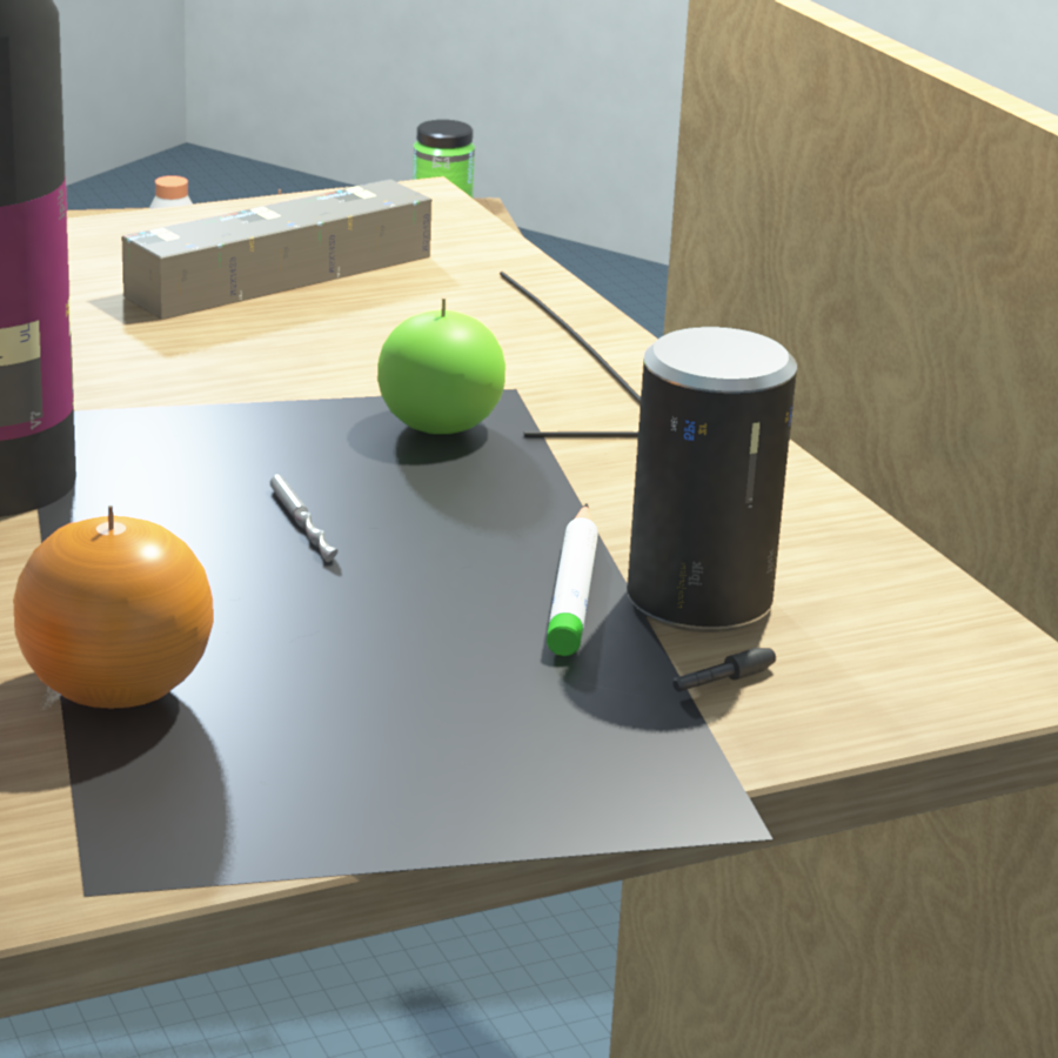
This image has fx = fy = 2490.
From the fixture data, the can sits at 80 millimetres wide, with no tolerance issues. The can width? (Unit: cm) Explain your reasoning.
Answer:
Actual size = 8.0 cm, as given
So the width is 8.0 cm.
